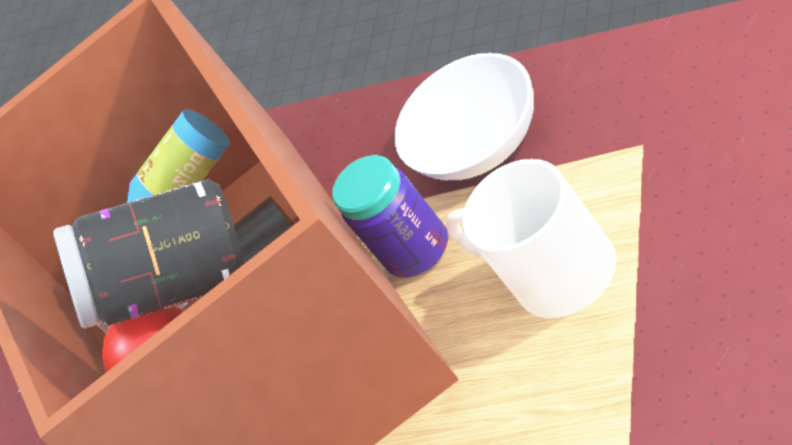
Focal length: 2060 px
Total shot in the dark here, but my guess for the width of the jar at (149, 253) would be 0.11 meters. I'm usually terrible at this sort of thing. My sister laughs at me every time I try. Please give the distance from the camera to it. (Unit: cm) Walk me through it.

Real span ~ 8.4 cm
Opposite edges: (135, 201), (166, 307)
Span in the image = sqrt((166 - 135)**2 + (307 - 201)**2) = 110 px
Depth = focal length * real span / span in the image = 2060 * 8.4 / 110 = 157.3 cm
